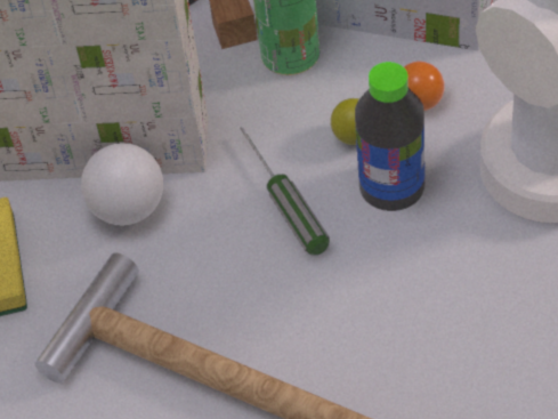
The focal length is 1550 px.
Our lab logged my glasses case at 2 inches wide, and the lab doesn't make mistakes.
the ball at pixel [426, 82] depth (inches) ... 51.2
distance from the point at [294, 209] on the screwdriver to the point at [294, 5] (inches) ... 6.9
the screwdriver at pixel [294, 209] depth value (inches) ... 49.4
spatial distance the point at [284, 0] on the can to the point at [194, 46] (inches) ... 3.5
